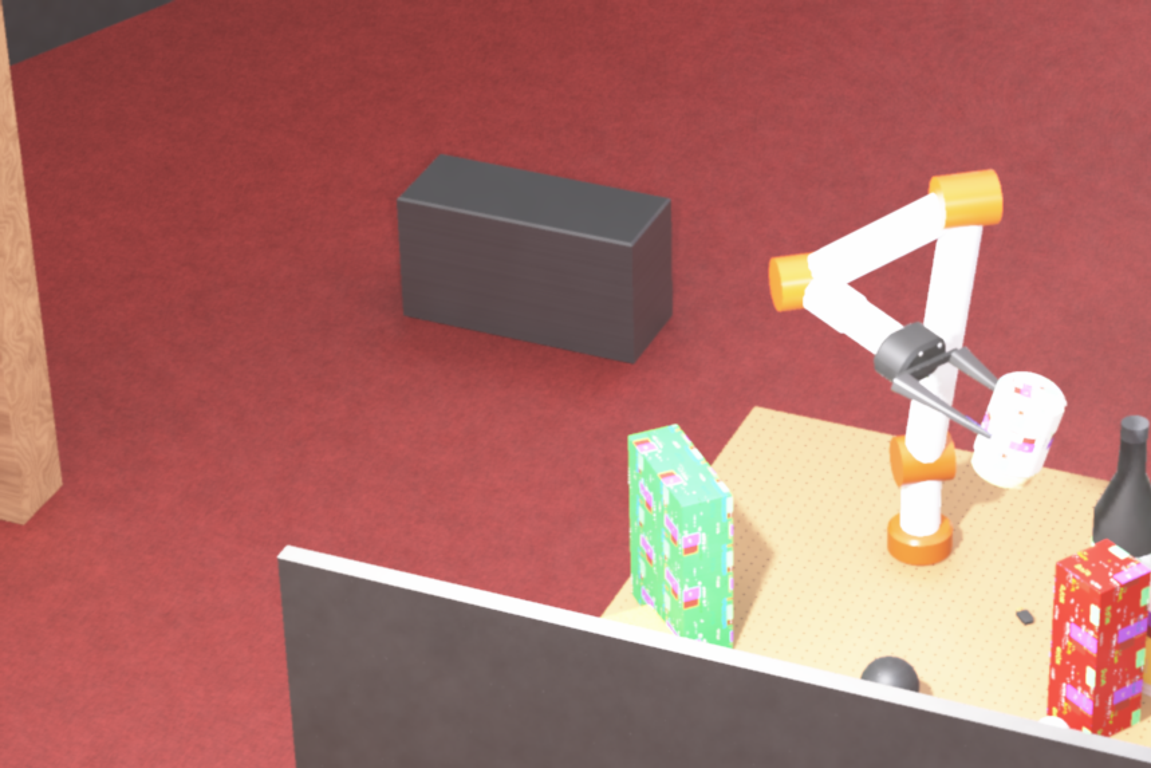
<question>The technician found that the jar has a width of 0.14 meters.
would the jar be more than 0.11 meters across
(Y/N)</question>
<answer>Y</answer>
